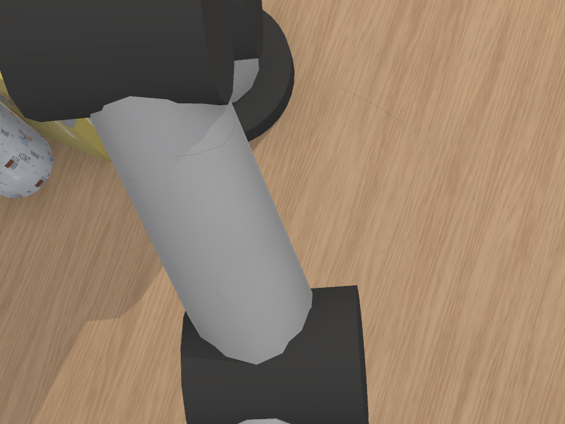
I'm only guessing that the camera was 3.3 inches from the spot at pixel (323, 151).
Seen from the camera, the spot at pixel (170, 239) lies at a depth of 21.3 inches.
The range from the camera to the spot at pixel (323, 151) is 32.8 inches.
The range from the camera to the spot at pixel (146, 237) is 32.9 inches.
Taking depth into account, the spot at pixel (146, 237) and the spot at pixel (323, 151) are 6.9 inches apart.
